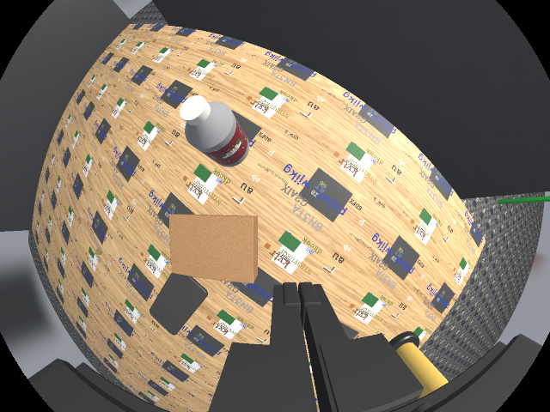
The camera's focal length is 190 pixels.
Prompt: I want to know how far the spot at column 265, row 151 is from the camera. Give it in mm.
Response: 291

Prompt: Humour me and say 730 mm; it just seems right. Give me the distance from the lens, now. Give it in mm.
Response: 291

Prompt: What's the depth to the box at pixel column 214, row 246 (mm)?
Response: 251

